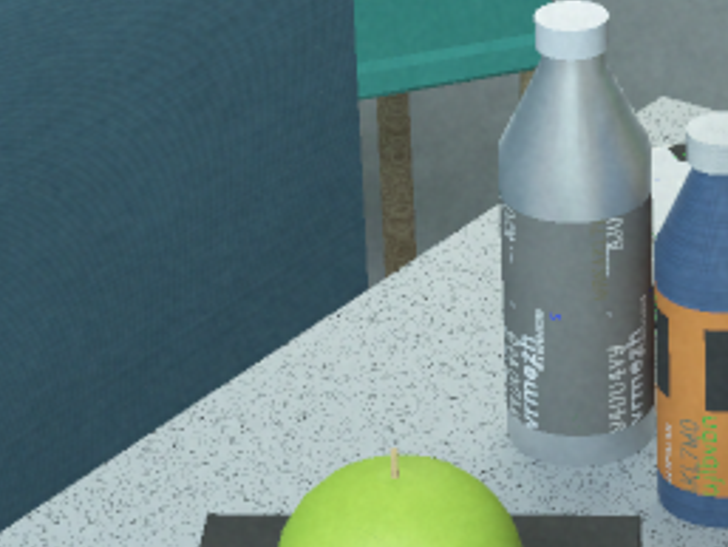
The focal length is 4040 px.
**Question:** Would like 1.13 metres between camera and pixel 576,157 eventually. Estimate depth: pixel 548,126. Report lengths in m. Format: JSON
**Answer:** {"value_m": 1.64}

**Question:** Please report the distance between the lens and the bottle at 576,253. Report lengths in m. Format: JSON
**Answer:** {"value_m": 1.65}

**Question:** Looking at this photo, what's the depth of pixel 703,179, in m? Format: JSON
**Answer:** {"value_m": 1.59}

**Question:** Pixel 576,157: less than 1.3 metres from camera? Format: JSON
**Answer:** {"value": false}

